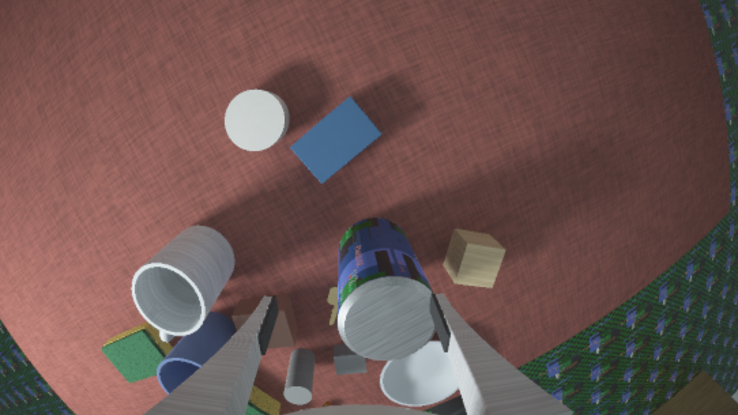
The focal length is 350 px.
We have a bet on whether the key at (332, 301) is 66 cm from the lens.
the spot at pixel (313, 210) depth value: 31 cm
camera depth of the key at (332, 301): 33 cm
